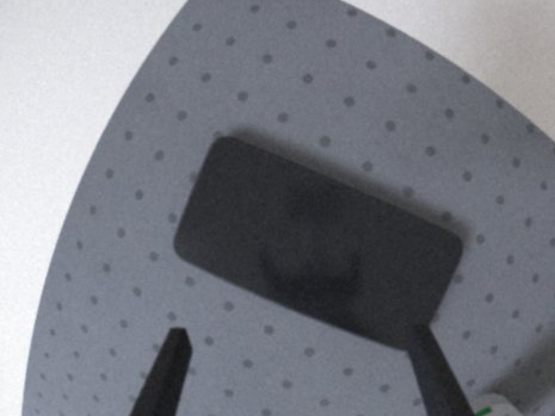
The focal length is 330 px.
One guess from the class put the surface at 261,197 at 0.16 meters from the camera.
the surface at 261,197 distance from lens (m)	0.17
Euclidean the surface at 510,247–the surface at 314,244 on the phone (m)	0.12
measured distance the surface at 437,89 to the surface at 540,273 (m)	0.14
